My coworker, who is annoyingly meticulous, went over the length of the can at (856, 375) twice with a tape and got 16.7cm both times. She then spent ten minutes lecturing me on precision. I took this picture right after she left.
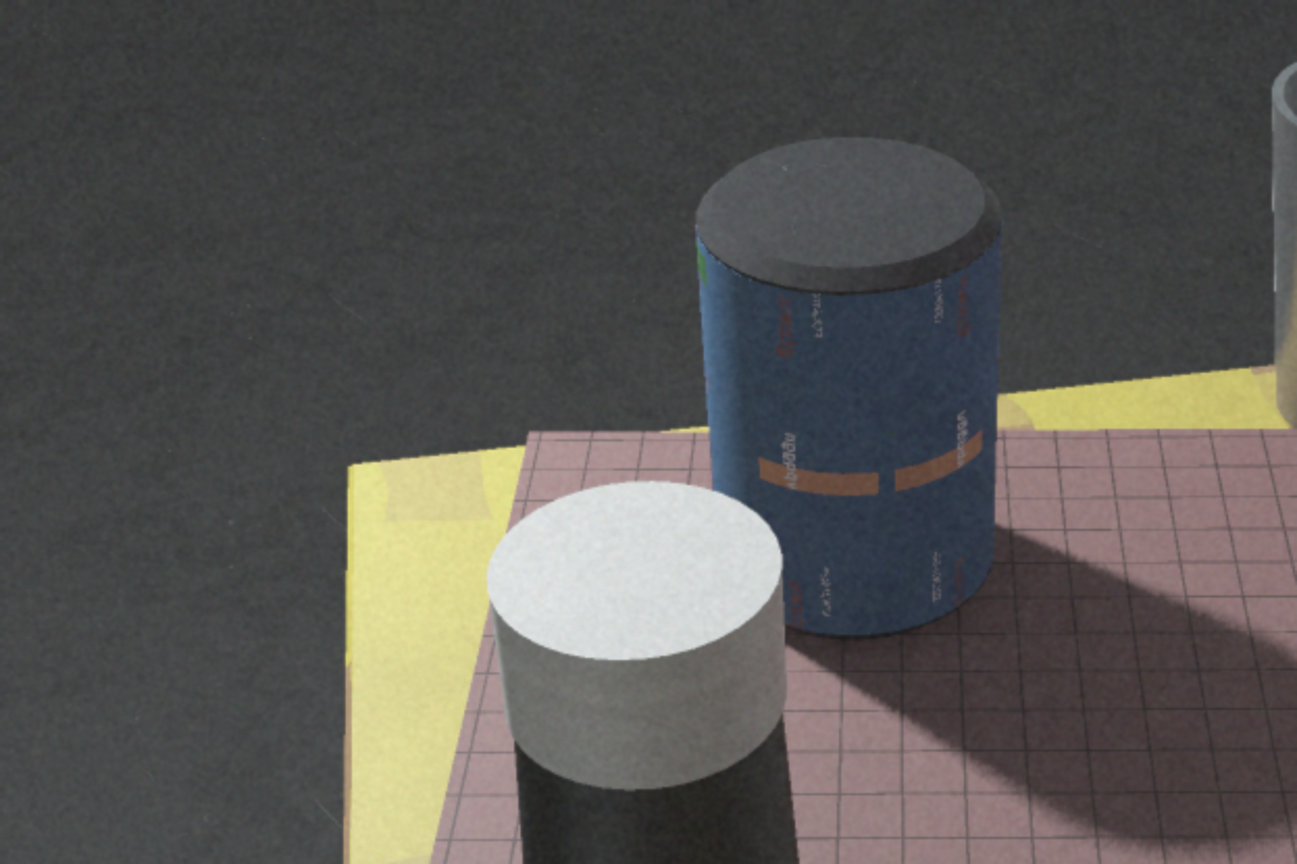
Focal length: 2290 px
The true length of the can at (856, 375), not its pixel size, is 16.7cm.
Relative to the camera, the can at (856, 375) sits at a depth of 71.2cm.
